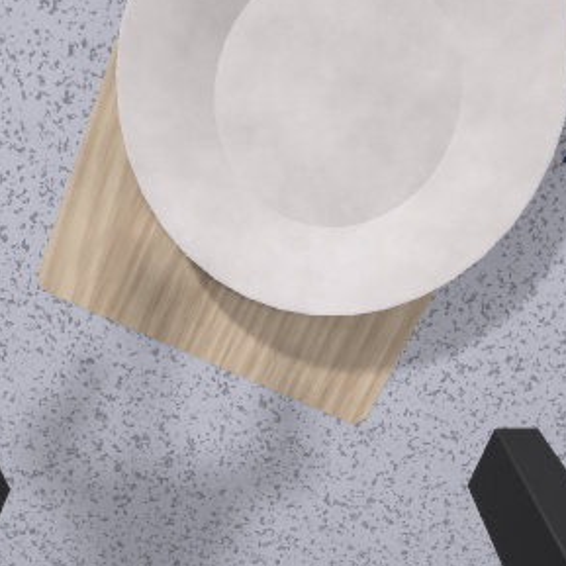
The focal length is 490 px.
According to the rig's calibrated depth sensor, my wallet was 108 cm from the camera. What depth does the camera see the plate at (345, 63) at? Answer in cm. 31.8 cm
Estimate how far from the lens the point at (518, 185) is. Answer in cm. 31.8 cm
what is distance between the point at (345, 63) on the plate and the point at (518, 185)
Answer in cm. 12.8 cm
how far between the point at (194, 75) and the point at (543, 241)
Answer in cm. 24.8 cm
